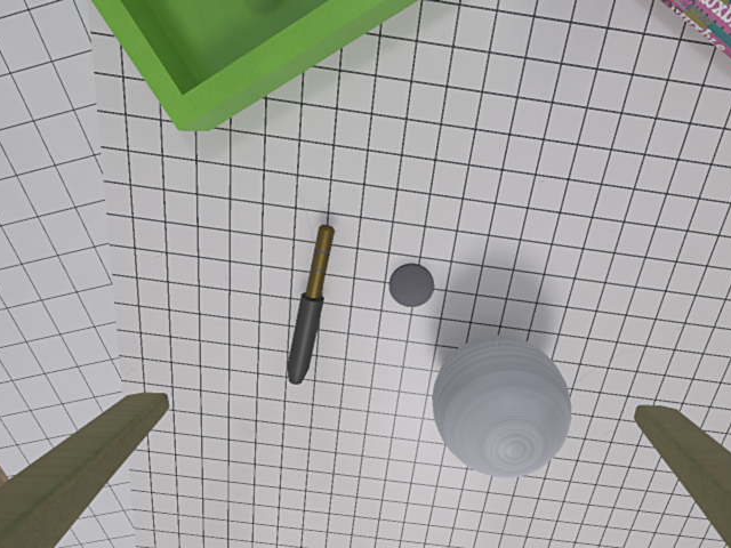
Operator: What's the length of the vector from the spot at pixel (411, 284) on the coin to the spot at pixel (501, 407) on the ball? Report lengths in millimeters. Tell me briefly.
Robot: Roughly 59 millimeters.
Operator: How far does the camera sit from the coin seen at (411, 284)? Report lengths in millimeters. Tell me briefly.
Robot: Maybe 168 millimeters.
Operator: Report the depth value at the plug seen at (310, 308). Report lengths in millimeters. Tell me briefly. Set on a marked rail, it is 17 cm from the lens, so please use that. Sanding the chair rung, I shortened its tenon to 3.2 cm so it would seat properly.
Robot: The stated value is 170 millimeters.
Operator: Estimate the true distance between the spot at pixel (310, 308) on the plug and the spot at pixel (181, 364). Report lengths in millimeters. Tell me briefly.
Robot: 71 millimeters
